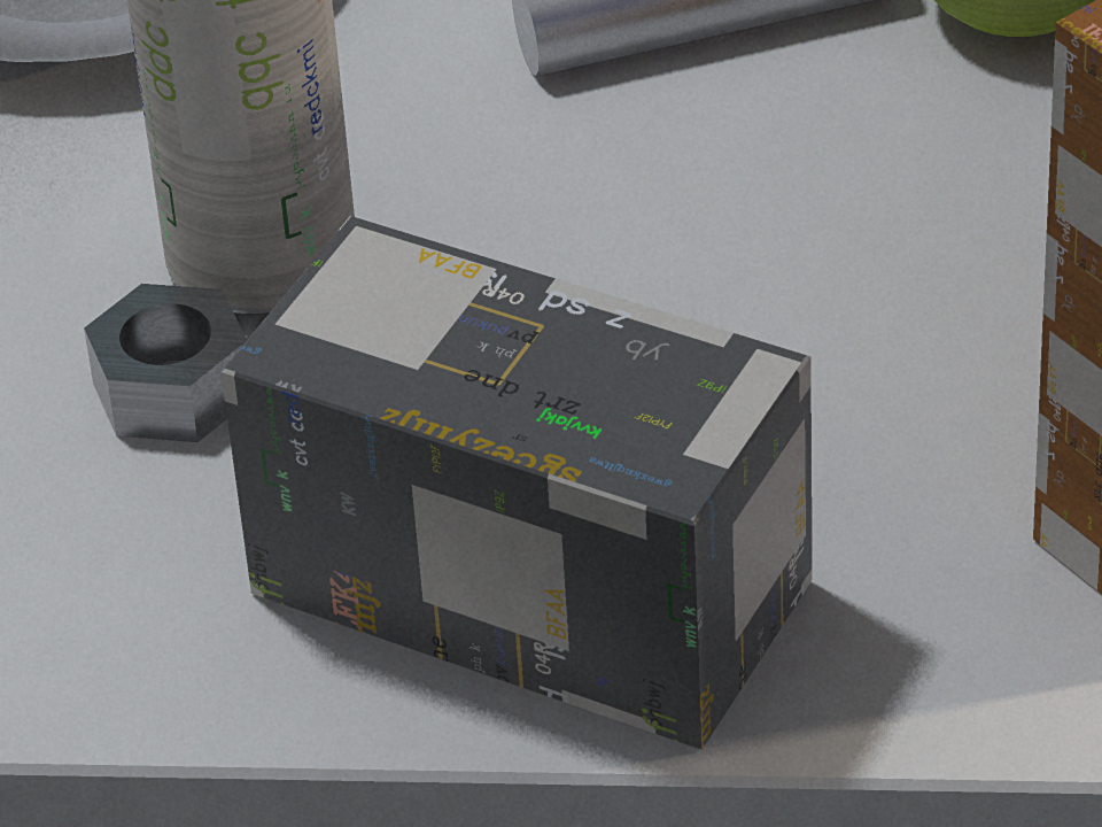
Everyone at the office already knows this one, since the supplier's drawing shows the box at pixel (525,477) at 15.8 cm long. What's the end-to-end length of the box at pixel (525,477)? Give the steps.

Actual size ≈ 15.8 cm (given)
No estimate is needed, so the answer is 15.8 cm.
